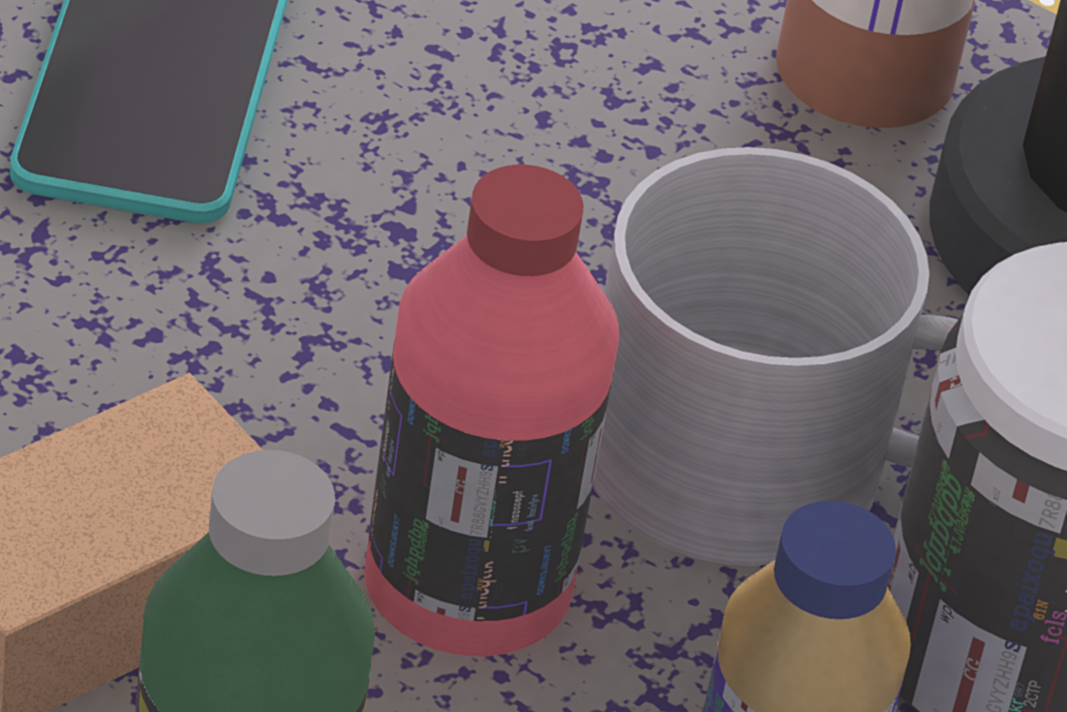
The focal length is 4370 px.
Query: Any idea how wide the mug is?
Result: 8.4 cm.
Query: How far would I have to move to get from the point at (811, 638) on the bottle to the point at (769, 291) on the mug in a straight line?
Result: 21 cm.
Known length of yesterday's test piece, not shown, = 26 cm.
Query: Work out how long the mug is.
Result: 12.2 cm.
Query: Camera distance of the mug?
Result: 132.1 cm.
